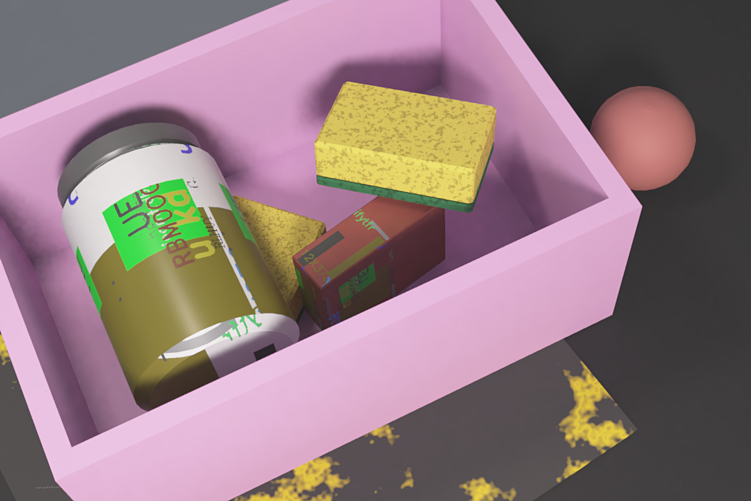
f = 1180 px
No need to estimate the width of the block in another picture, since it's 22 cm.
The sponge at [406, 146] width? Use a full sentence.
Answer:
Measured across, the sponge at [406, 146] comes to 6.1 cm.
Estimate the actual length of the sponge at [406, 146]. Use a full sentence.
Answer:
The overall length of the sponge at [406, 146] works out to 9.1 cm.
